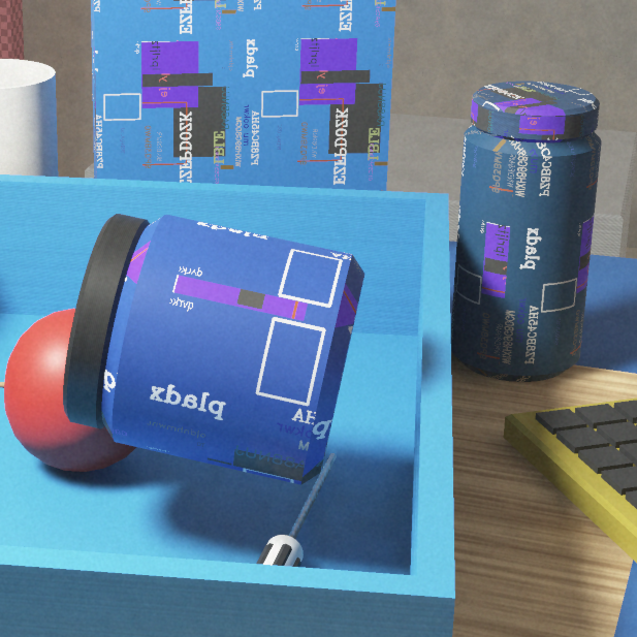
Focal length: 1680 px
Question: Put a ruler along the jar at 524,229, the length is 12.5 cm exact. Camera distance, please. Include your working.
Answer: True size = 12.5 cm (as stated)
Edge pixels: (508, 380), (538, 82)
Apparent size = √((538 - 508)² + (380 - 82)²) = 300 px
Distance from the camera = focal length × true size / apparent size = 1680 × 12.5 / 300 = 70.0 cm
